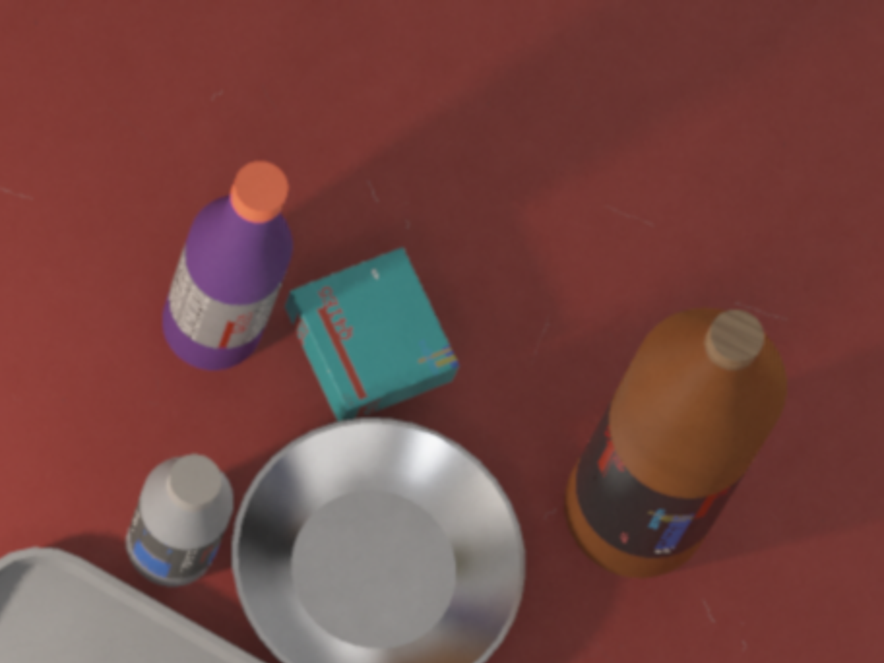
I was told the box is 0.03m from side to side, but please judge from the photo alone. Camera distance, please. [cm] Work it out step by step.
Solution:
Real size ≈ 7.9 cm
Endpoints: (310, 363), (430, 308)
Size in the image = √((430 - 310)² + (363 - 308)²) = 132 px
Focal length ≈ 6840 px
Depth = focal length · real size / size in the image = 6840 · 7.9 / 132 = 409.4 cm
